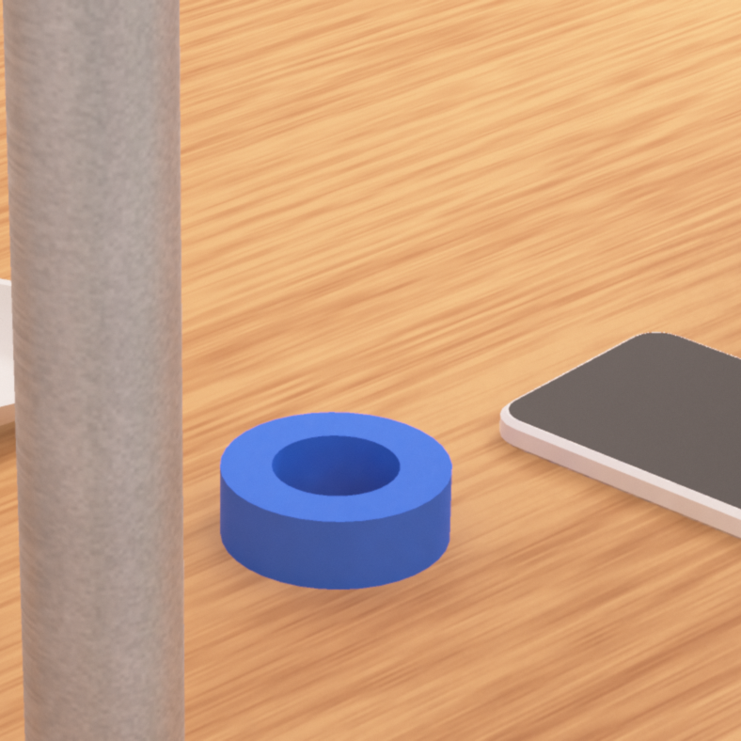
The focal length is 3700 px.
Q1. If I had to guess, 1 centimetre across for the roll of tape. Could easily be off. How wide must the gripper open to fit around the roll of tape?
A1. approximately 5.7 centimetres

